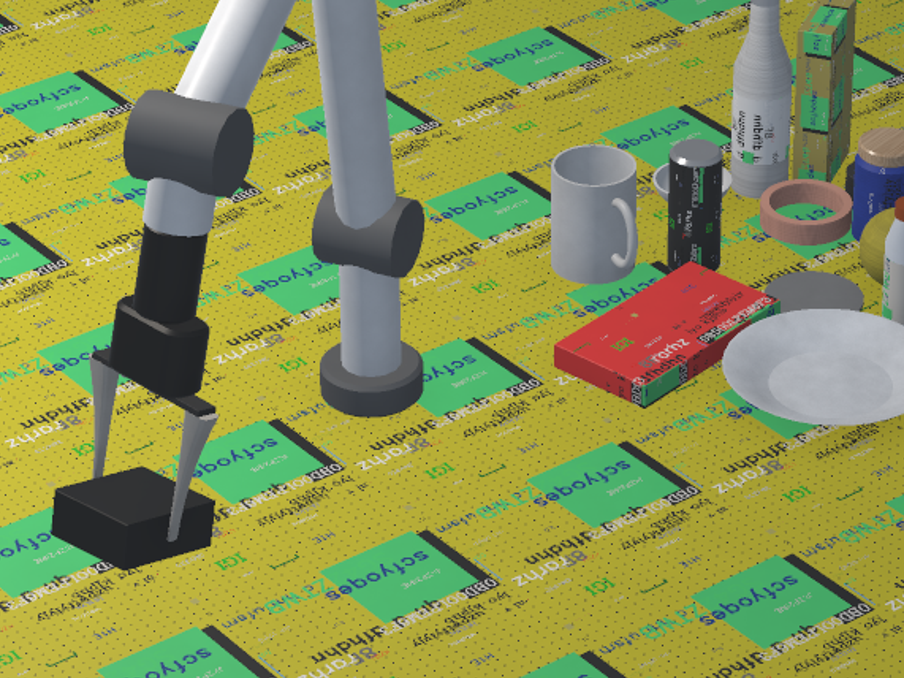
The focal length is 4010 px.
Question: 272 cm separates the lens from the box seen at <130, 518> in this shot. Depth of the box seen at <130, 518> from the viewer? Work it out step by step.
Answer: Depth = 272.0 cm (as stated)
So the depth is 272.0 cm.
